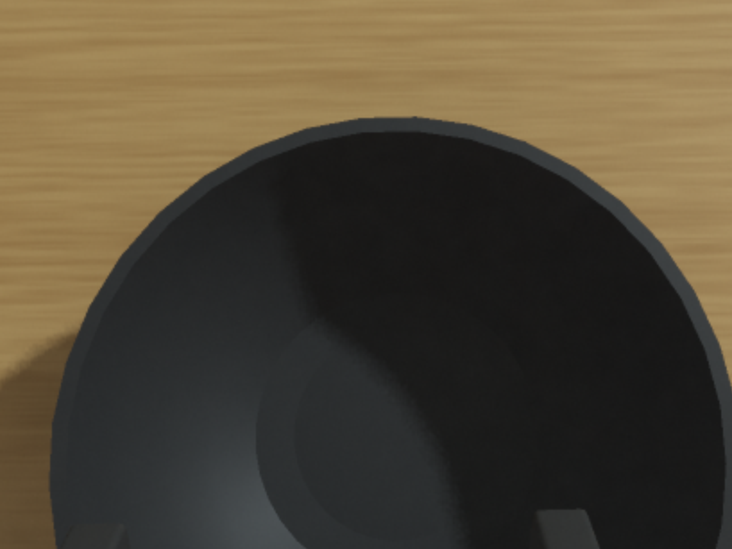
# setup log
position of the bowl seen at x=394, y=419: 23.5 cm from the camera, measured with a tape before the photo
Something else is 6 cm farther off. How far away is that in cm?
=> 29.5
